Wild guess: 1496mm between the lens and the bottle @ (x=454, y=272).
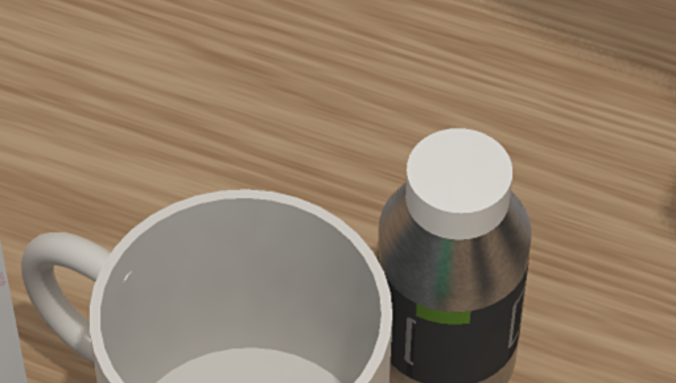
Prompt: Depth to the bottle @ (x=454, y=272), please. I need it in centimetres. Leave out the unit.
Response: 68.4

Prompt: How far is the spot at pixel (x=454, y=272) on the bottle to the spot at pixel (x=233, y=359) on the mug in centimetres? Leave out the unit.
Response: 9.6

